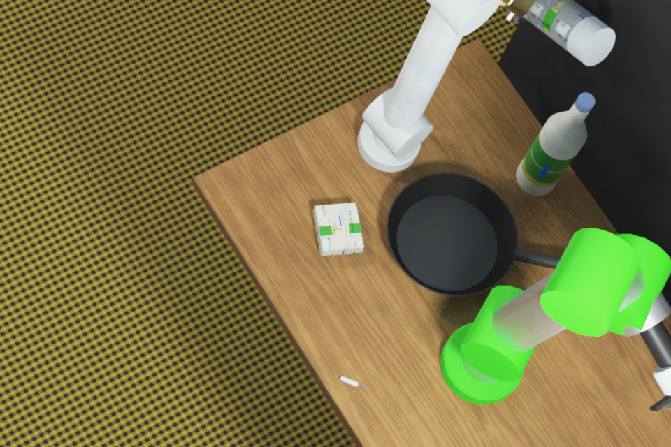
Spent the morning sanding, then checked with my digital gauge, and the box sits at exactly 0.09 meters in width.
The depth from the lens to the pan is 3.15 meters.
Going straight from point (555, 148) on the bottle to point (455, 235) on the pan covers 0.28 meters.
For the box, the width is 0.09 meters.
